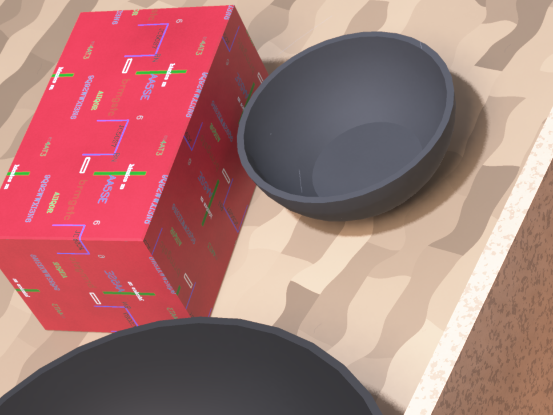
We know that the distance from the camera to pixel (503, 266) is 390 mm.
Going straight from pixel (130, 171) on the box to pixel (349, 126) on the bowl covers 82 mm.
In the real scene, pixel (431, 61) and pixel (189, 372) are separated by 126 mm, point to point.
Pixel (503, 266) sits 390 mm from the camera.
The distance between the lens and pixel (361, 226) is 529 mm.
